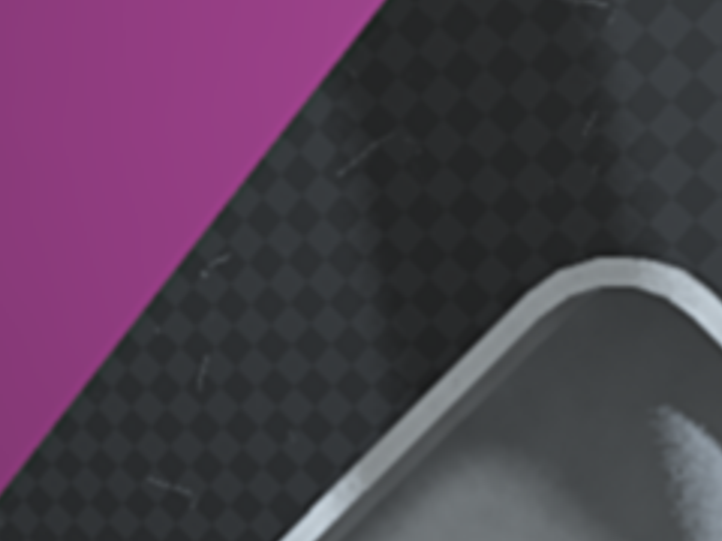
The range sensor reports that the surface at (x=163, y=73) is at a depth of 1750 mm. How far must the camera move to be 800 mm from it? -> 950 mm
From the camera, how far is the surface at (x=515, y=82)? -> 385 mm
